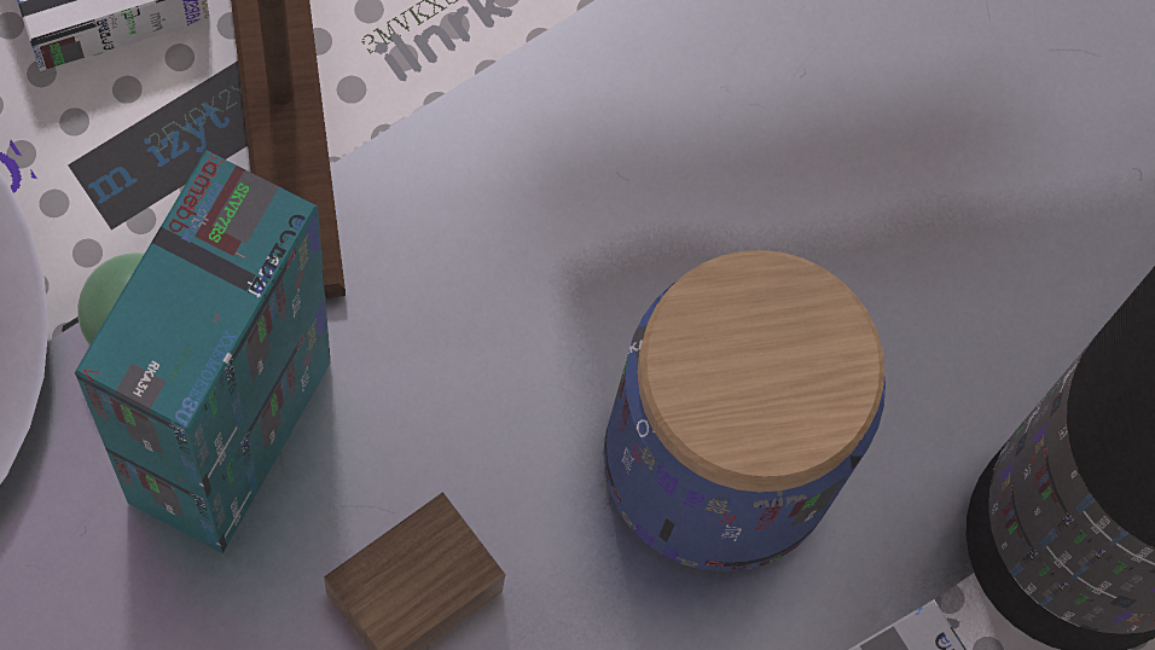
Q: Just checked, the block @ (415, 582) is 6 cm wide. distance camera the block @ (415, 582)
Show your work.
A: Real span = 6.0 cm (given)
Edge pixels: (351, 628), (476, 538)
Apparent span = sqrt((476 - 351)^2 + (628 - 538)^2) = 154 px
Focal length ≈ 2710 px
Distance from the camera = focal length * real span / apparent span = 2710 * 6.0 / 154 = 105.6 cm
